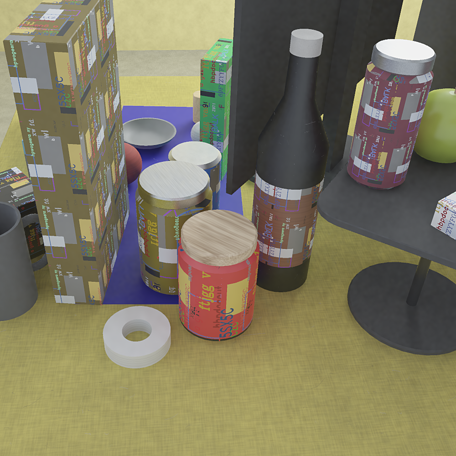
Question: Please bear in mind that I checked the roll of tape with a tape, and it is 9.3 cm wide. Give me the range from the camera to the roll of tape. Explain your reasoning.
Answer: Real size = 9.3 cm (your figure)
Edge pixels: (103, 337), (170, 337)
Size in the image = 170 - 103 = 67 px
Focal length: about 570 px
Distance from the camera = focal length * real size / size in the image = 570 * 9.3 / 67 = 79.1 cm
